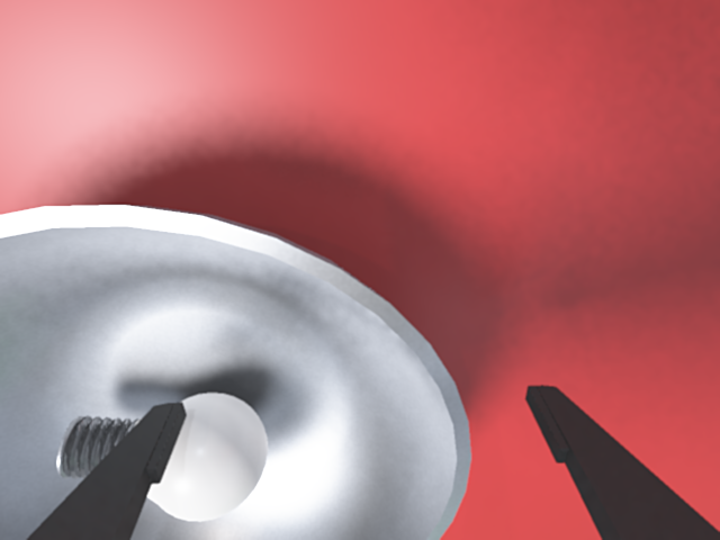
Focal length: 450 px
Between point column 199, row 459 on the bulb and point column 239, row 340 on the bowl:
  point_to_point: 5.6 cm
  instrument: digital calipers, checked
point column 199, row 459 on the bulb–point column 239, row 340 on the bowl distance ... 5.6 cm
